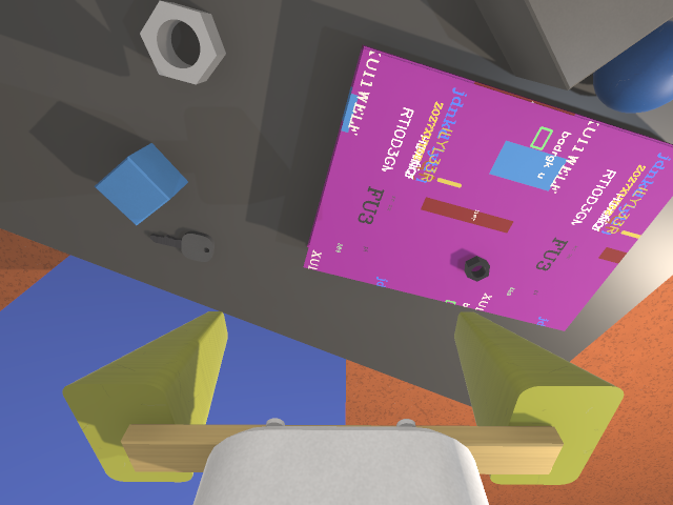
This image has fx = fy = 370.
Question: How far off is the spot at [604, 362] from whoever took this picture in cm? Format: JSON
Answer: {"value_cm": 129.6}

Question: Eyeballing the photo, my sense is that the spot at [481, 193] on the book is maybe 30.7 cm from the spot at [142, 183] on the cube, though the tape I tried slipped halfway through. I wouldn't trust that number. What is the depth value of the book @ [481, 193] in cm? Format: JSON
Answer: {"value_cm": 20.5}

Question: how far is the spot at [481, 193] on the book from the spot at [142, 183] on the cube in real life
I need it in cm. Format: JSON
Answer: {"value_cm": 18.7}

